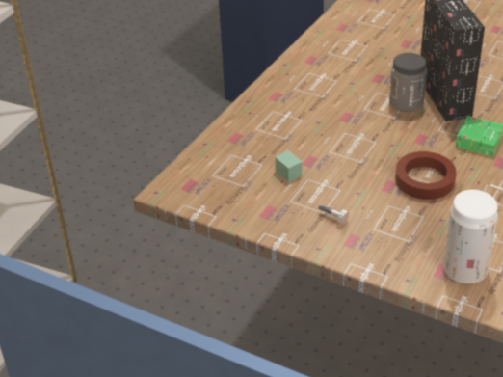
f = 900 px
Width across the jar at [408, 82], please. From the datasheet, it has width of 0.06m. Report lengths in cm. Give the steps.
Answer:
Physical size ≈ 6.0 cm (given)
No estimate is needed, so the answer is 6.0 cm.
